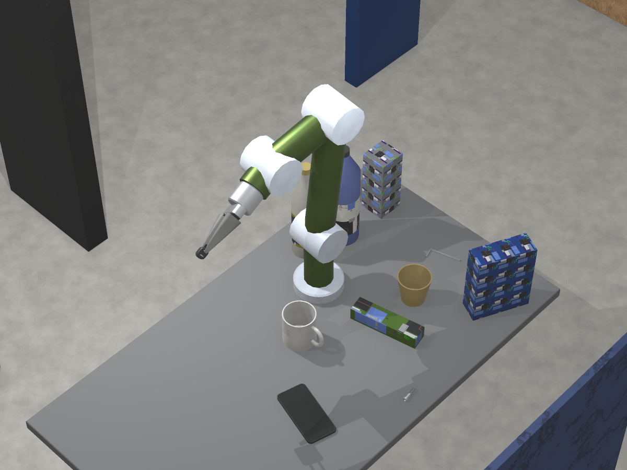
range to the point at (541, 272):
4.6m
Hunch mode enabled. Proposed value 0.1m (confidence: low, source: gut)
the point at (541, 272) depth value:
4.6m
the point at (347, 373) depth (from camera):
3.5m
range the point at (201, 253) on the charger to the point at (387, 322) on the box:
0.6m
